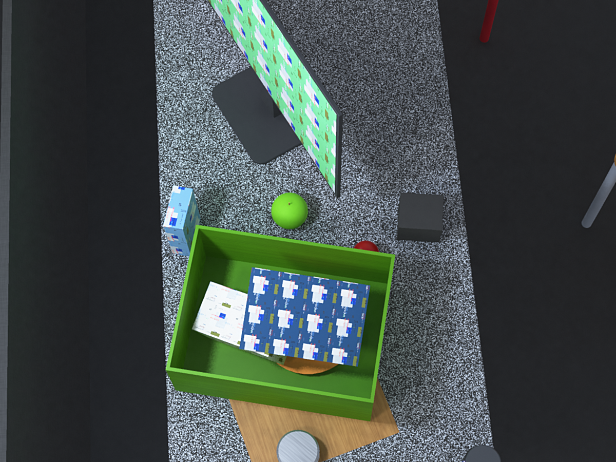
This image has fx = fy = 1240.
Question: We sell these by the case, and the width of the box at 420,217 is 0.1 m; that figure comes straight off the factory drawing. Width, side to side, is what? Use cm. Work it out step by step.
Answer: Physical size = 10.0 cm (from the question)
Answer: 10.0 cm
